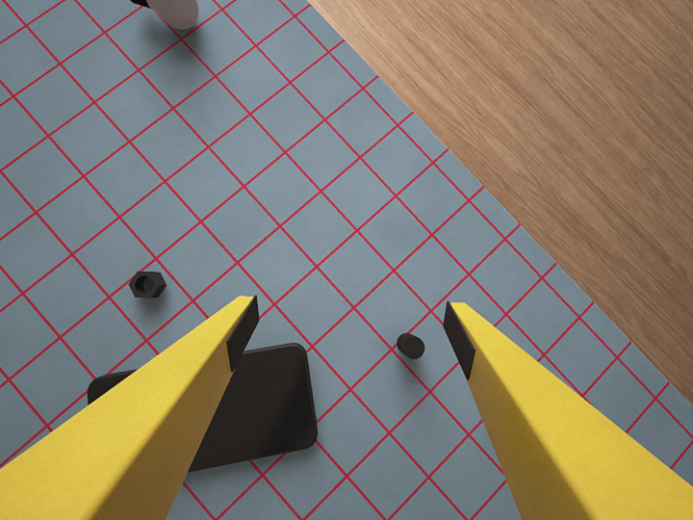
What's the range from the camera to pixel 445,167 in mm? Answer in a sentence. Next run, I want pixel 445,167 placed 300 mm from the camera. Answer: Seen from the camera, pixel 445,167 lies at a depth of 259 mm.
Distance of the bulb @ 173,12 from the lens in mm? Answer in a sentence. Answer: The depth at the bulb @ 173,12 is 235 mm.
